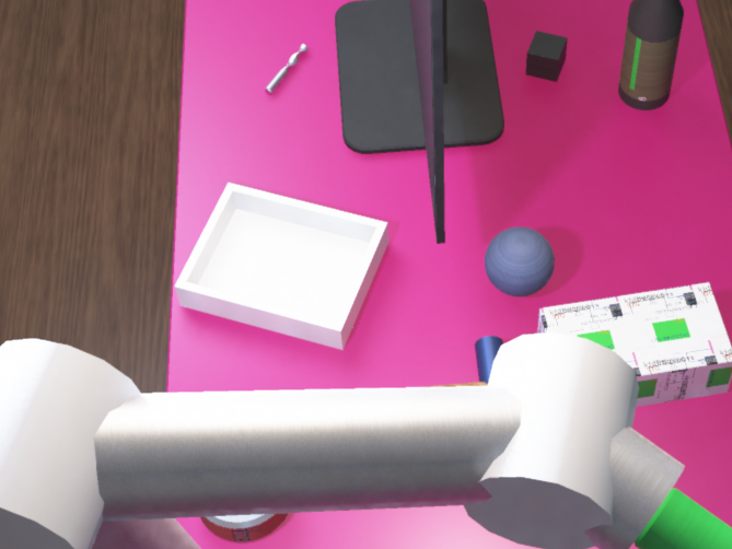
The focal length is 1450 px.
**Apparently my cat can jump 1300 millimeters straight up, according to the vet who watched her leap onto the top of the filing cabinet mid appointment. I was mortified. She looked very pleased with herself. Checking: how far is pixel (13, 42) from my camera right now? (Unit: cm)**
259.2

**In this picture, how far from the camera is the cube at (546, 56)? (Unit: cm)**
153.2

